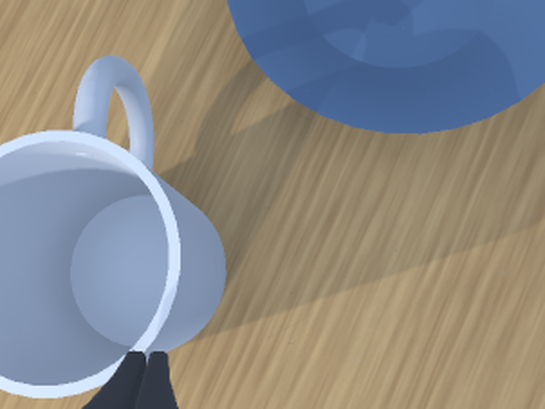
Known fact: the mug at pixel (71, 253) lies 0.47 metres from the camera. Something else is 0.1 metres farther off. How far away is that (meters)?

0.57 metres

